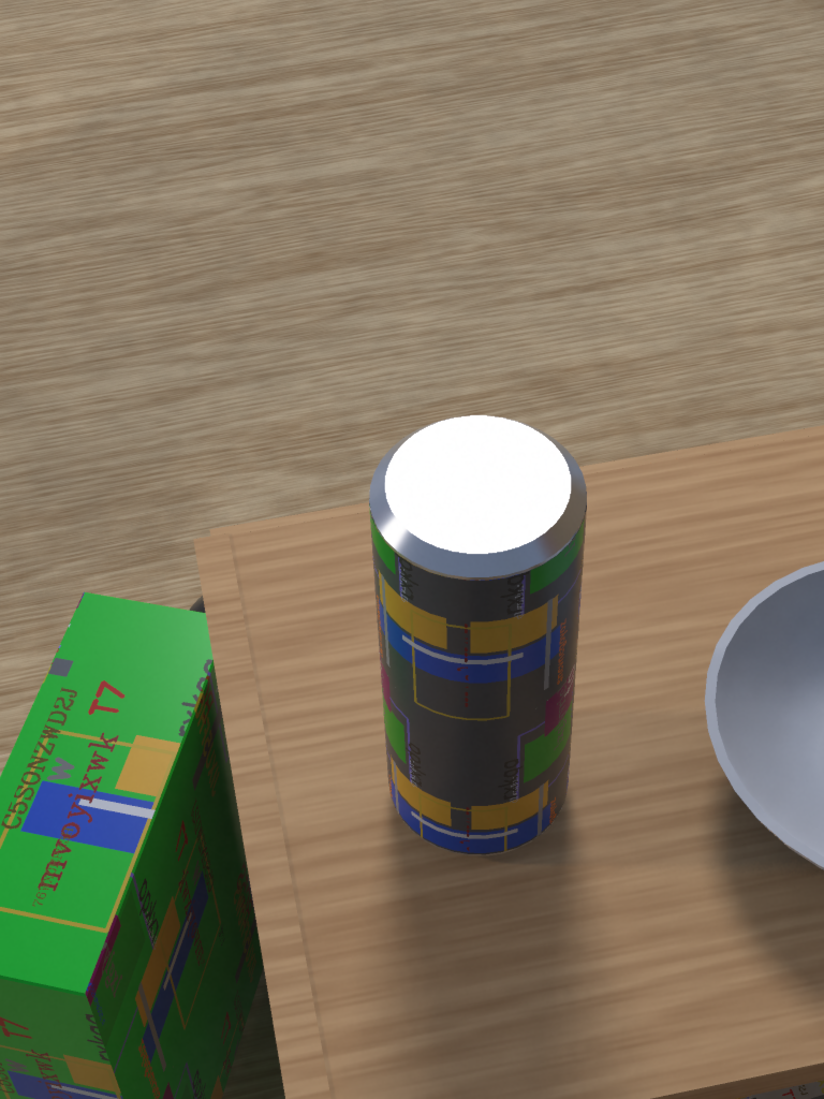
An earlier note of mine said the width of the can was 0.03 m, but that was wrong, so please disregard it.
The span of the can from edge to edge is 0.051 m.
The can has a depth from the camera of 0.444 m.
